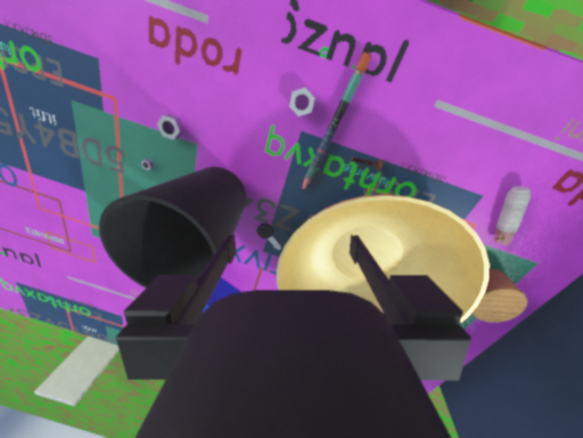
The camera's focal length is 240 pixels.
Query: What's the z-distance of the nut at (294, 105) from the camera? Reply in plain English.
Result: 199 millimeters or so.
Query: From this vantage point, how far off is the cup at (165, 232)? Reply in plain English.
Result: 221 millimeters from the camera.
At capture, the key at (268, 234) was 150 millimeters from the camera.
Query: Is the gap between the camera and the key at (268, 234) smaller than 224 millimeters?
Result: yes
